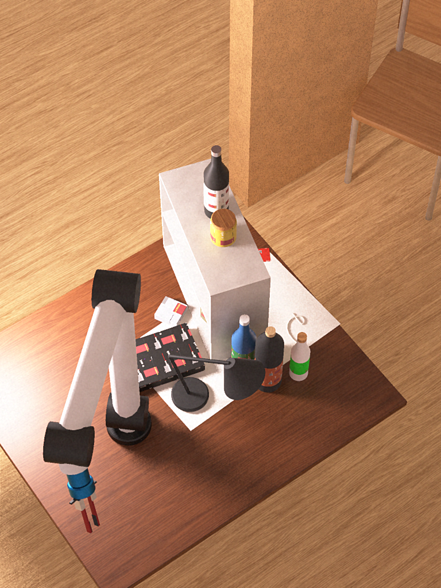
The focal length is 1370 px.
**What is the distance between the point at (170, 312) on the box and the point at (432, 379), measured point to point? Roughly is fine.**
Around 1.3 metres

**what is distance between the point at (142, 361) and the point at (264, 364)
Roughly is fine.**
Around 0.4 metres

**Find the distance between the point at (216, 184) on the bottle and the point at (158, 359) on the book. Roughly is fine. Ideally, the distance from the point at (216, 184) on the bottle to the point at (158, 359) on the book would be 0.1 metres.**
Around 0.6 metres

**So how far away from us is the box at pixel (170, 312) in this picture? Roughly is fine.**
Around 4.5 metres

